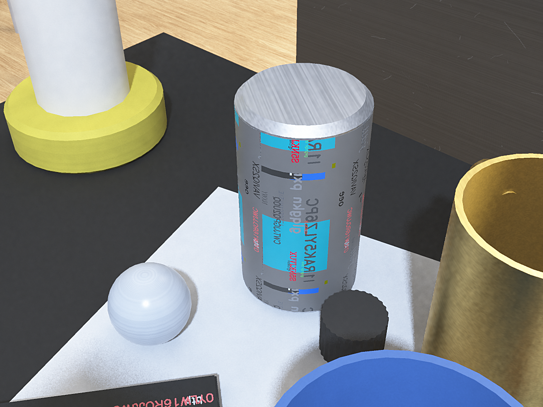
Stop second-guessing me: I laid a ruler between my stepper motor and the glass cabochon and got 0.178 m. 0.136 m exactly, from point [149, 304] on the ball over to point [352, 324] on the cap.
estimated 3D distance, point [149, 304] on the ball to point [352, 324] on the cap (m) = 0.136
